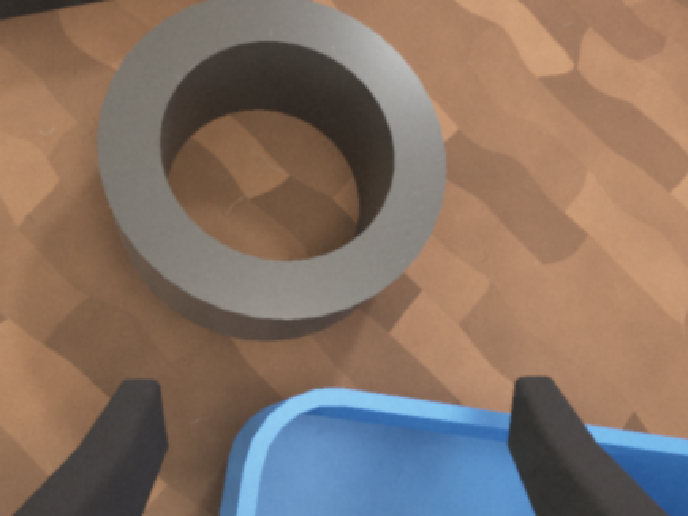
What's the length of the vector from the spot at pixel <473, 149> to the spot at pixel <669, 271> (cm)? 10.3 centimeters.
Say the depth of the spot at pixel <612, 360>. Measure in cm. 27 centimeters.
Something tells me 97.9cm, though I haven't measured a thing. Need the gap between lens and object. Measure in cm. 27 centimeters.
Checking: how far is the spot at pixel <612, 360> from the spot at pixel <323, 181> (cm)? 14.2 centimeters.
